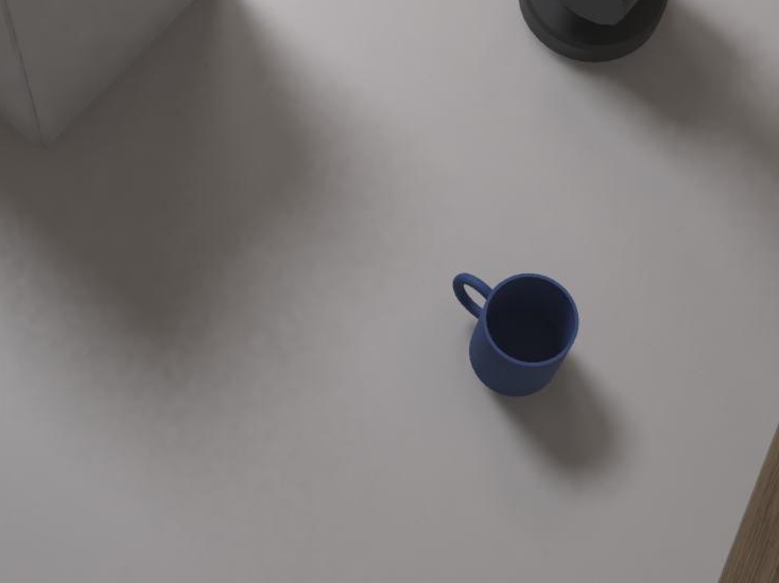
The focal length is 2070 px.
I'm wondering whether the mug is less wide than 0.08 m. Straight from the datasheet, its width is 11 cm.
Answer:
No.
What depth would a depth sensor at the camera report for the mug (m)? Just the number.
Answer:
2.3
